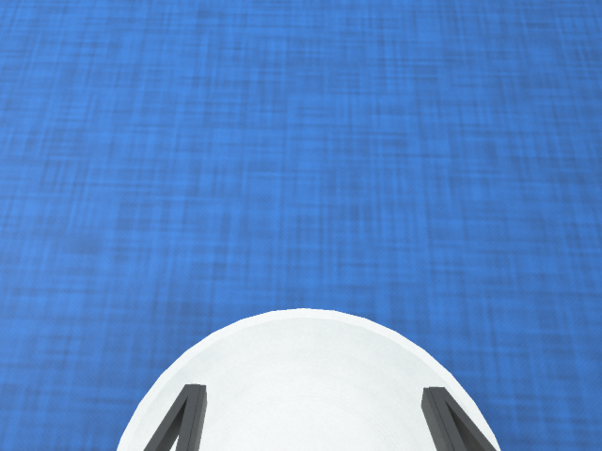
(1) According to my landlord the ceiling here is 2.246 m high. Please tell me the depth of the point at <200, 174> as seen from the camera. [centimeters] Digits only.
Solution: 22
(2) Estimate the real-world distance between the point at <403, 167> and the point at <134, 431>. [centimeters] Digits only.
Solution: 14.7
